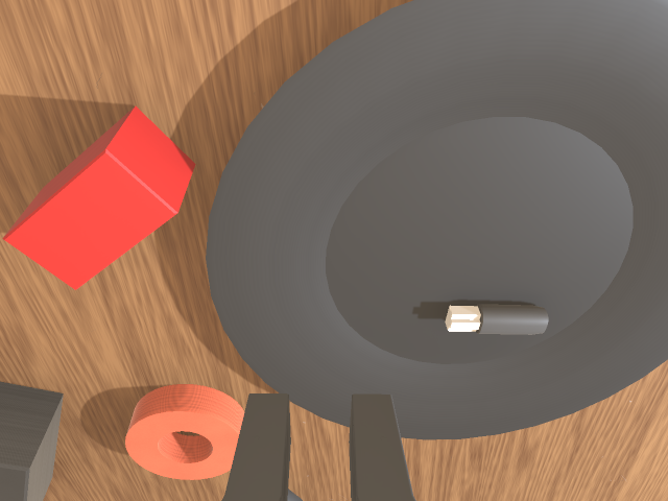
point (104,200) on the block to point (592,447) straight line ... 347 mm
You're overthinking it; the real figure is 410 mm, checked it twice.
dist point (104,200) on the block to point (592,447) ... 410 mm
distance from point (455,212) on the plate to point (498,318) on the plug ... 75 mm
